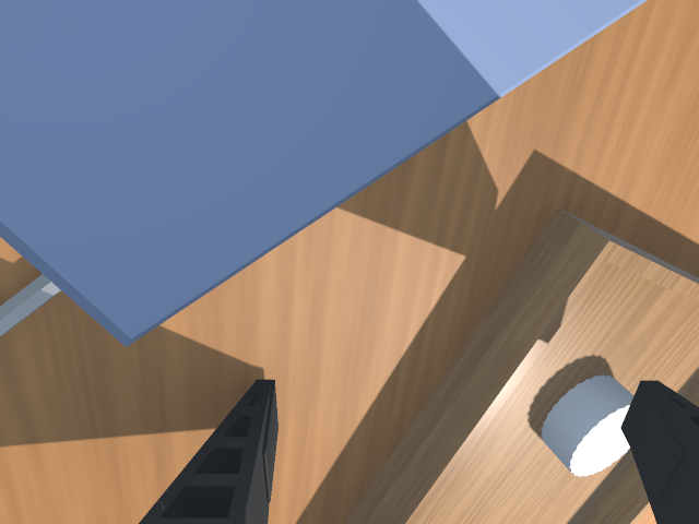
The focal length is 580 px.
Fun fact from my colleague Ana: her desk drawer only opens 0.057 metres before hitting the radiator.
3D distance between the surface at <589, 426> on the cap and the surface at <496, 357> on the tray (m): 0.051
